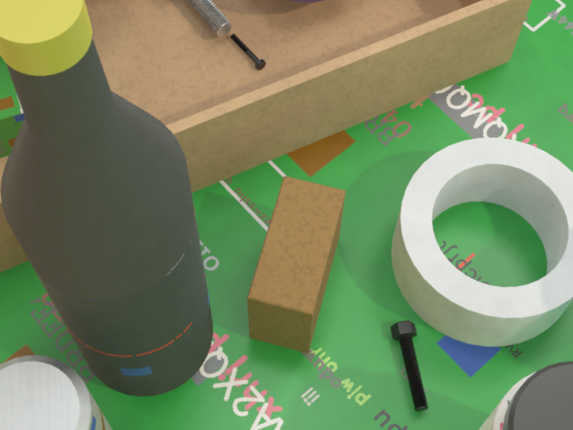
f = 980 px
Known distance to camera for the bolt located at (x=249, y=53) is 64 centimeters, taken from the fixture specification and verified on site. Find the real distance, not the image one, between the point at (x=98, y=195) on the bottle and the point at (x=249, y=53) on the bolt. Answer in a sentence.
From the point at (x=98, y=195) on the bottle to the point at (x=249, y=53) on the bolt it is 30.1 centimeters.

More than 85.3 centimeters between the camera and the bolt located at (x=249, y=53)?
No

